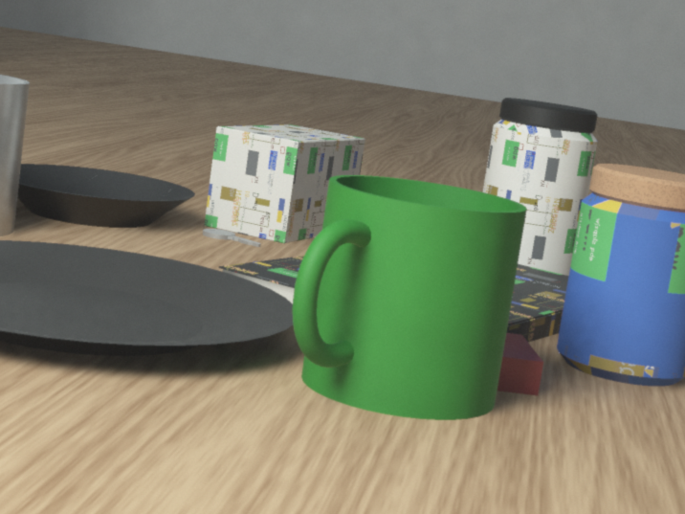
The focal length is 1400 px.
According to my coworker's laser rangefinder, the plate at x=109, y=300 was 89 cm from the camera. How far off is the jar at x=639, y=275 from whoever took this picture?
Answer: 87 cm
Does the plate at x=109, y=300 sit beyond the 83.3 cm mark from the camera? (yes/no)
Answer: Yes
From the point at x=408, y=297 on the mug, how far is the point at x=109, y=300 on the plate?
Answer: 24.2 cm
